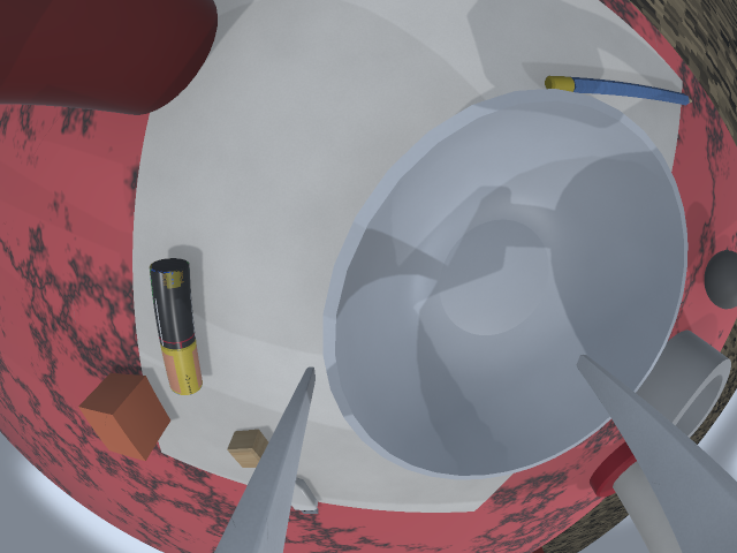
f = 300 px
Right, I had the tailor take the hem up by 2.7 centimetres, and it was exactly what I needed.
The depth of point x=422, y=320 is 12 centimetres.
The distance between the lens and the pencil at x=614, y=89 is 8.5 centimetres.
